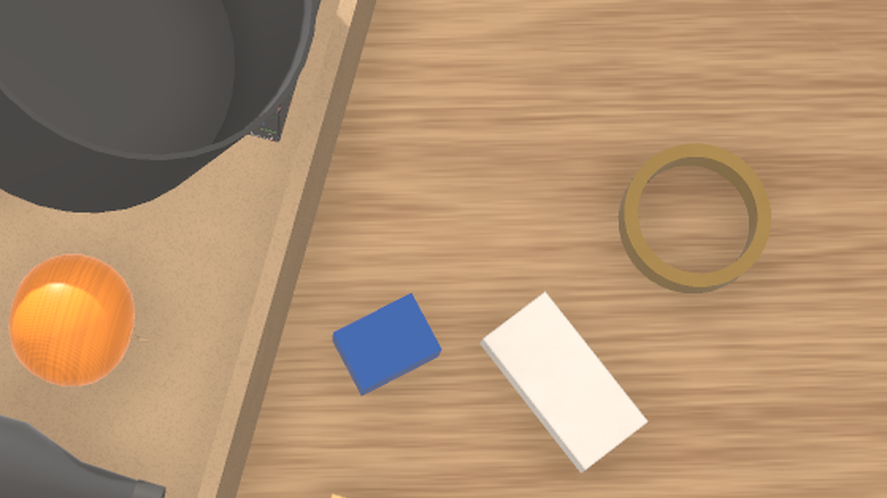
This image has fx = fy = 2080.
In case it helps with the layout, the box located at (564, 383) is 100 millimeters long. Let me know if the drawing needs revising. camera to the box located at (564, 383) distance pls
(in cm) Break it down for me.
Real span = 10.0 cm (as stated)
Endpoints: (513, 317), (613, 446)
Span in the image = √((613 - 513)² + (446 - 317)²) = 163 px
Distance = focal length × real span / span in the image = 2080 × 10.0 / 163 = 127.6 cm
